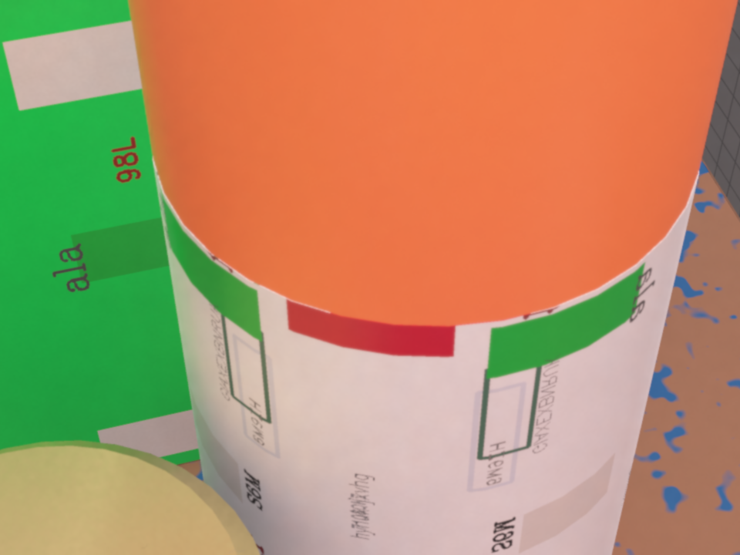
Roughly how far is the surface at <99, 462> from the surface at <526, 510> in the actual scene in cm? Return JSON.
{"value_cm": 7.2}
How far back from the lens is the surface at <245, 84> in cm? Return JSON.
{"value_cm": 17.7}
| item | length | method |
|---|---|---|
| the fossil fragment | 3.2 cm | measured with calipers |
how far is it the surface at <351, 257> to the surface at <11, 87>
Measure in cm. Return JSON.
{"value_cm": 10.8}
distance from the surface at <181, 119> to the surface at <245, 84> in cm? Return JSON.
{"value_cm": 2}
